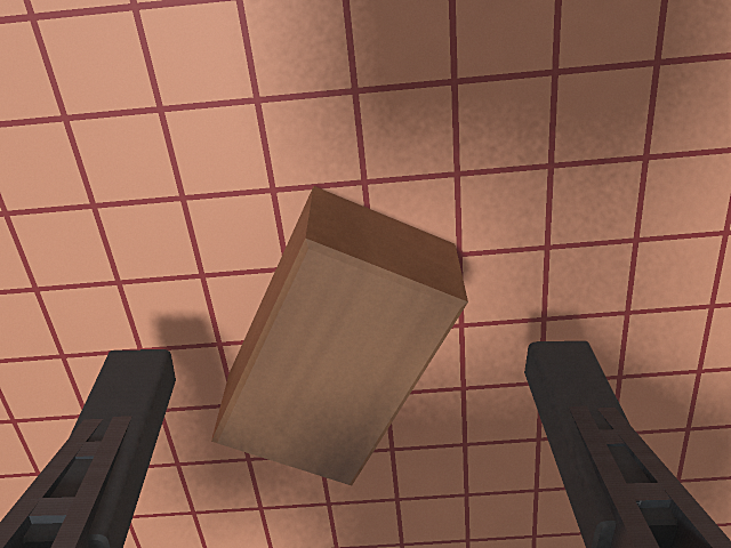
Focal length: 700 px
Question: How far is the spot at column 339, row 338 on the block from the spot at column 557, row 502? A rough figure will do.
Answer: 9 cm

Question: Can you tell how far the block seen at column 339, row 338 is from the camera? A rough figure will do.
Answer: 12 cm

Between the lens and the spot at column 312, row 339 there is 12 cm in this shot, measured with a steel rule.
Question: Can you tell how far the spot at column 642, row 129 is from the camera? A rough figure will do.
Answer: 12 cm

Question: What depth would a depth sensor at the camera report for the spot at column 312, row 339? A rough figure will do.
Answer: 12 cm

